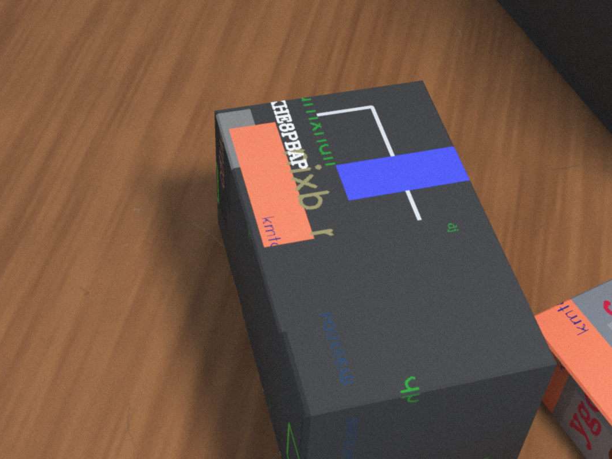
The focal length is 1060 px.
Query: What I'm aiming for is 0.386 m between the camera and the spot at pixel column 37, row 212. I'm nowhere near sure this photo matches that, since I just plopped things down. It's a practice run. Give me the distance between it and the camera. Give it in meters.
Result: 0.43
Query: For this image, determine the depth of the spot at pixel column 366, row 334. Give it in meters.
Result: 0.322
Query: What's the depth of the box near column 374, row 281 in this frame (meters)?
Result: 0.335
